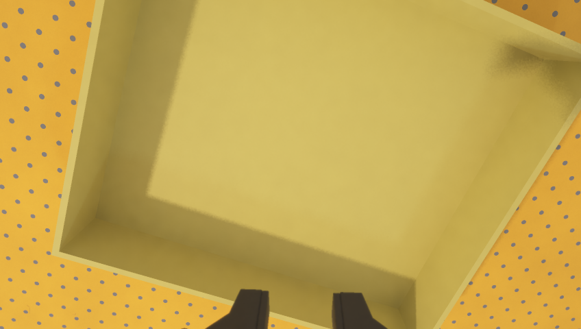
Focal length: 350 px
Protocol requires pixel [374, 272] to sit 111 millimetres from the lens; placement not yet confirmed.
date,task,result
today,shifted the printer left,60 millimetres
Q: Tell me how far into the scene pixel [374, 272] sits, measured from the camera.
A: 290 millimetres
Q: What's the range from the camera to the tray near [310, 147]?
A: 253 millimetres
